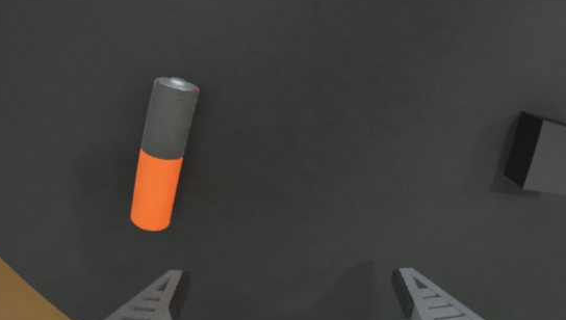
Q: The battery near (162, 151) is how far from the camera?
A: 10.5 centimeters
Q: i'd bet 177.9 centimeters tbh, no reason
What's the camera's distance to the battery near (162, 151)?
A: 10.5 centimeters
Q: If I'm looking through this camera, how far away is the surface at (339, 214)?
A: 12.6 centimeters
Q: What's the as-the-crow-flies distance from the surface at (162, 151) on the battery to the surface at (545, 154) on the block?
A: 12.9 centimeters
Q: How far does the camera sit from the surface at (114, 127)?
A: 11.7 centimeters
